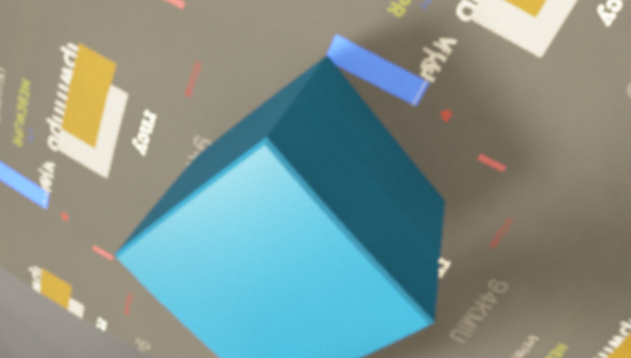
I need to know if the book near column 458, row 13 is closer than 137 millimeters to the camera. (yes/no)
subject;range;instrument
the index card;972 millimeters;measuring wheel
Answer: yes
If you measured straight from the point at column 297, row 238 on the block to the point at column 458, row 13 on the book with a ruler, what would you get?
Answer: 46 millimeters
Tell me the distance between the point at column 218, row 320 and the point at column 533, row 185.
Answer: 61 millimeters
